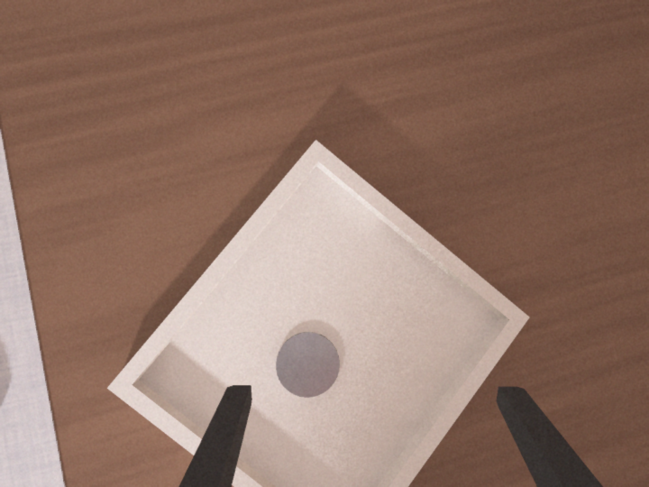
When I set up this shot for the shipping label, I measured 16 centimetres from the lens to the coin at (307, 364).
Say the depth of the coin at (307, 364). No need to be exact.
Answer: 16 centimetres
